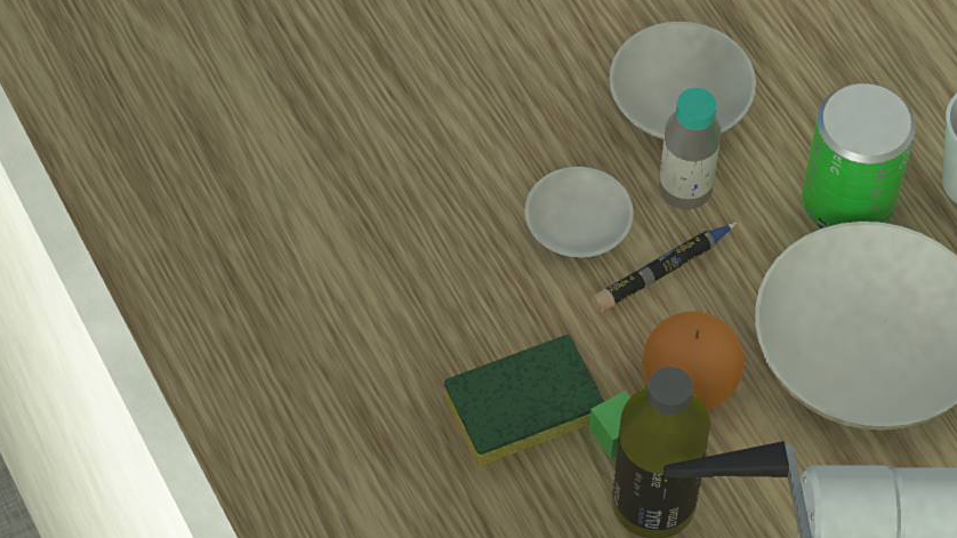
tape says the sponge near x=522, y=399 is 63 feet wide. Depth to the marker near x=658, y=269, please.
6.4 feet
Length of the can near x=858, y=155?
0.4 feet
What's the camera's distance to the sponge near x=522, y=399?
6.2 feet
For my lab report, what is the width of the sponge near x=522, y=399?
I think there's been a mix-up: it looks like 0.2 feet, not 63 feet.
